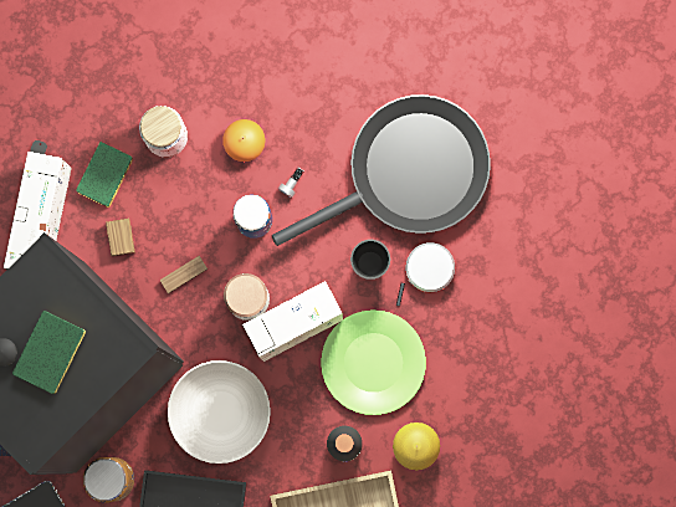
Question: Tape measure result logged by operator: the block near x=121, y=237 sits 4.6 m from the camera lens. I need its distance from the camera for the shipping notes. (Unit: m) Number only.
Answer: 4.6

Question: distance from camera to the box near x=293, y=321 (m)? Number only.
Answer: 4.4

